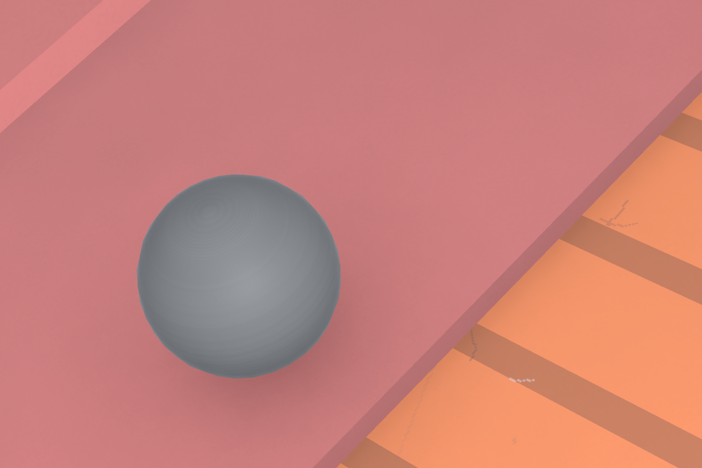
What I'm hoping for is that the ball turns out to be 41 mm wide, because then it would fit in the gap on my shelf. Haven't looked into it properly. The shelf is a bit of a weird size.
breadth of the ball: 43 mm
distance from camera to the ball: 364 mm
